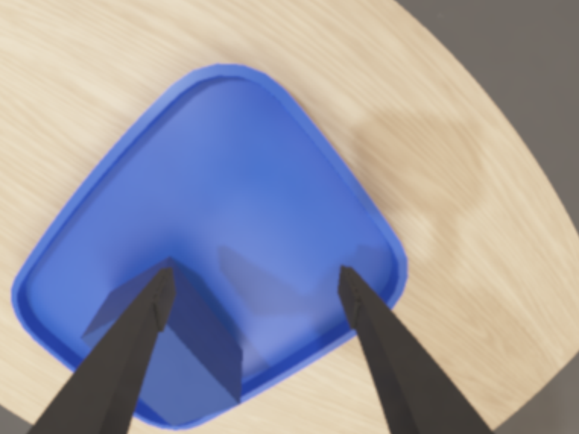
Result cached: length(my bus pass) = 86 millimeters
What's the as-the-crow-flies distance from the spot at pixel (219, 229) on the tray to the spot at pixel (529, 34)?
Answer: 215 millimeters
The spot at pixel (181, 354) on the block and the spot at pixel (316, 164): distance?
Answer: 112 millimeters
